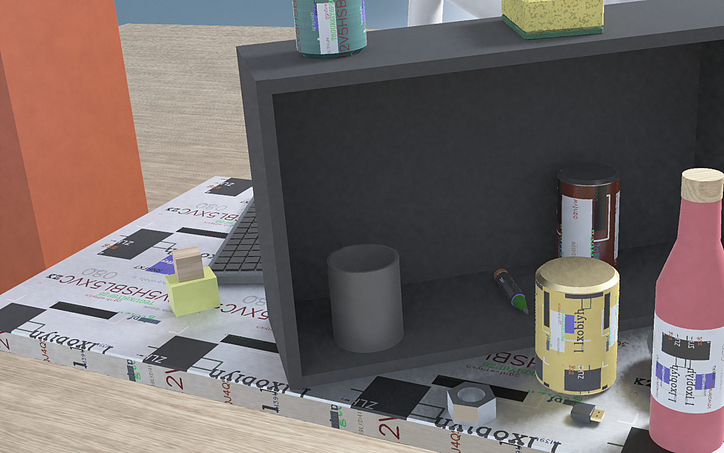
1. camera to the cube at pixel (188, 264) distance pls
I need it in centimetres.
107.7
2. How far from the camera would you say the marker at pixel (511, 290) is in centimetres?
102.6
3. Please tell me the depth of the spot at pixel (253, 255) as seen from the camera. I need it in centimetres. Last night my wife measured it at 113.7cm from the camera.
113.7
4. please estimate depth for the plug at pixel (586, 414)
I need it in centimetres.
79.7
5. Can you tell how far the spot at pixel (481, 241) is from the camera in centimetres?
104.7
